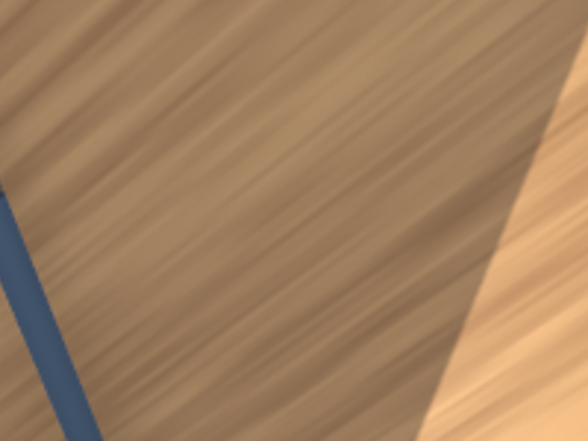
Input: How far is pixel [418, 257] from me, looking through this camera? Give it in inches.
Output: 8.4 inches
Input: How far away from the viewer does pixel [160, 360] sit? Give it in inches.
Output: 8.4 inches
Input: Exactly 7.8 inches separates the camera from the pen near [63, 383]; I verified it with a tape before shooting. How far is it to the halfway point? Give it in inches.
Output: 3.9 inches
